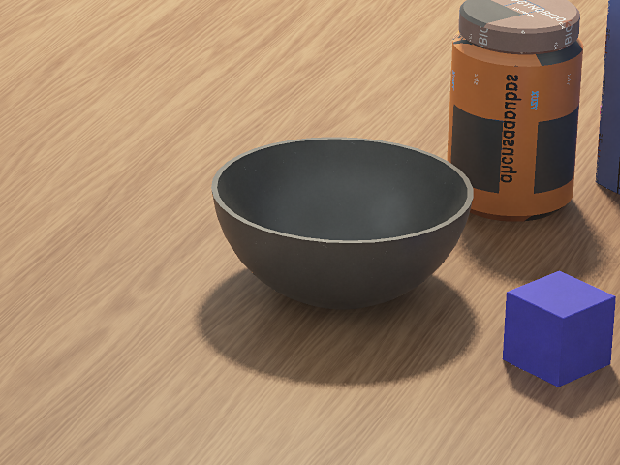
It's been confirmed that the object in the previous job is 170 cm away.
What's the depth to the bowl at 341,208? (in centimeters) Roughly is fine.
150
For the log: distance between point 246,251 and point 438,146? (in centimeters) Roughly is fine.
26
